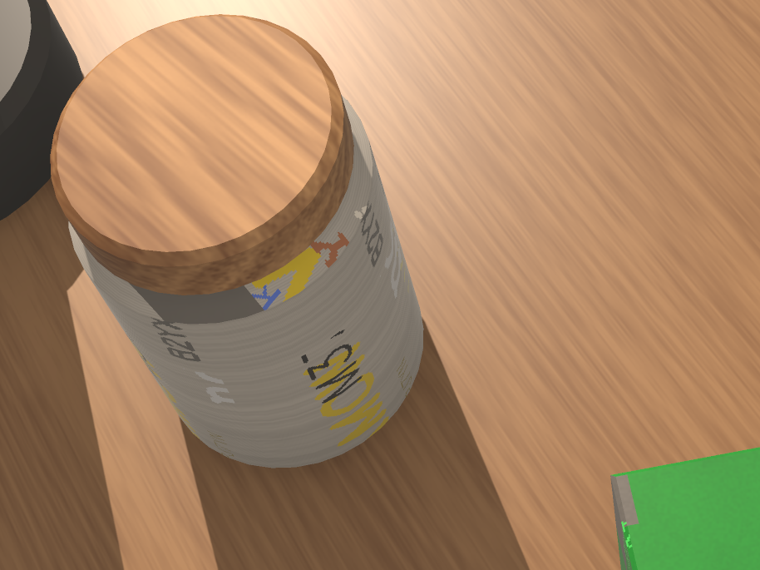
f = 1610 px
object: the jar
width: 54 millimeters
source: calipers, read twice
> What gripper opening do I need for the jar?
54 millimeters
